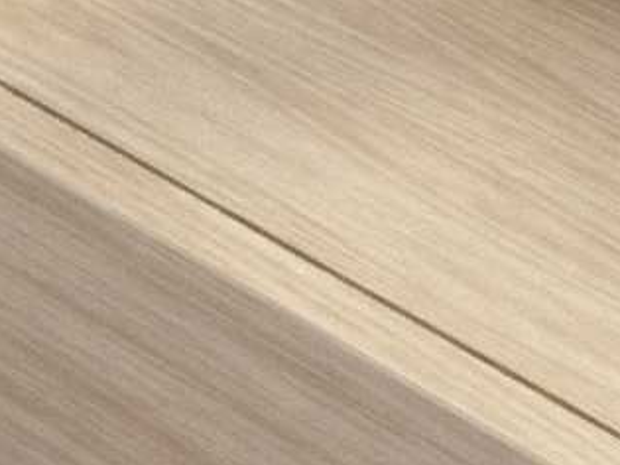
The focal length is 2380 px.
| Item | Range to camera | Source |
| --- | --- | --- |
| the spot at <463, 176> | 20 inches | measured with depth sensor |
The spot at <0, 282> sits 22 inches from the camera.
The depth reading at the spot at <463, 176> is 20 inches.
